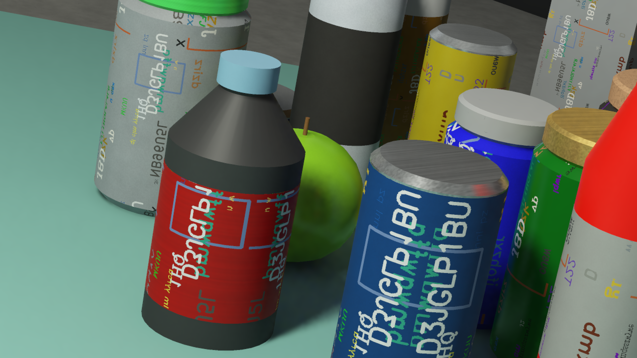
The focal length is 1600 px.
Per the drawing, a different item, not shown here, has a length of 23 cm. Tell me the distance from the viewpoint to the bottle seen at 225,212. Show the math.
Actual size ≈ 14.9 cm
Edges: (202, 348), (252, 51)
Size in pixels = √((252 − 202)² + (348 − 51)²) = 301 px
Depth = focal length × actual size ÷ size in pixels = 1600 × 14.9 ÷ 301 = 79.2 cm
